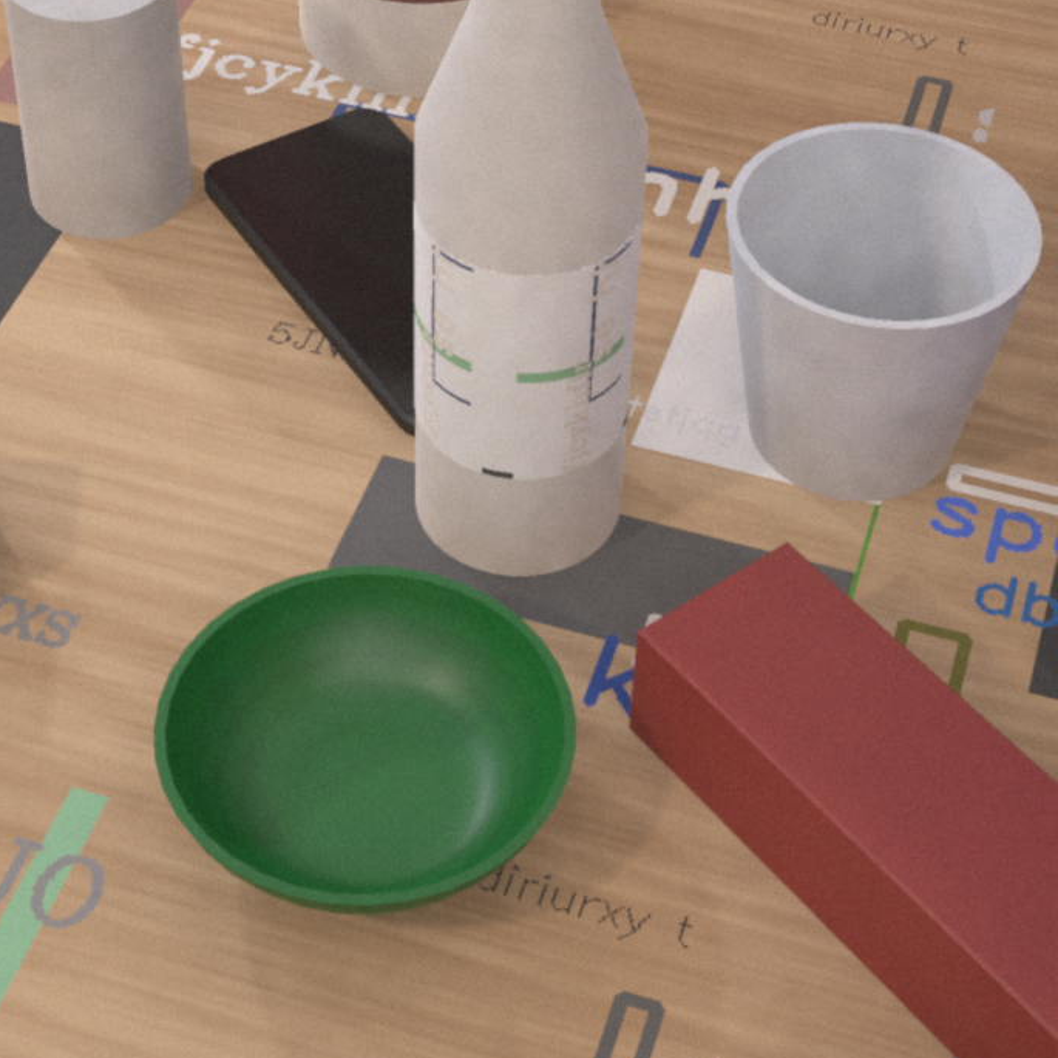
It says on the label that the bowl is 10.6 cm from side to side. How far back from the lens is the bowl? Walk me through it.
Real span = 10.6 cm, as given
Endpoints: (153, 739), (575, 739)
Span in the image = 575 - 153 = 422 px
Focal length ≈ 2580 px
Depth = focal length * real span / span in the image = 2580 * 10.6 / 422 = 64.8 cm
